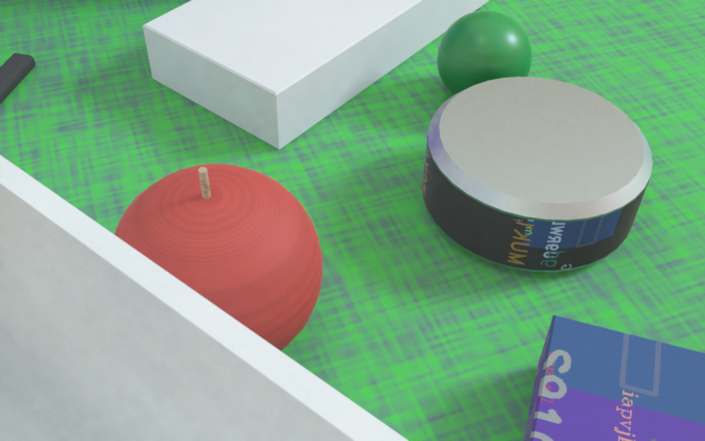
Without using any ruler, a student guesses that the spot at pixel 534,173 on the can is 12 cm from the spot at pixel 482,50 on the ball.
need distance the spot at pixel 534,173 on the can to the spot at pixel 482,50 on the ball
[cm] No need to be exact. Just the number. 8
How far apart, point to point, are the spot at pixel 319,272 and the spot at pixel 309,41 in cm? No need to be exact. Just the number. 14
